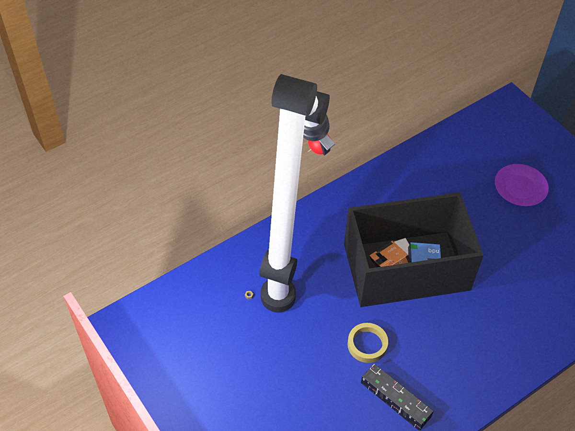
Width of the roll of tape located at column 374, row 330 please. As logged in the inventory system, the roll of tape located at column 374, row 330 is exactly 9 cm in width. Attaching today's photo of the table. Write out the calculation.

Physical size ~ 9.0 cm, as given
Answer: 9.0 cm
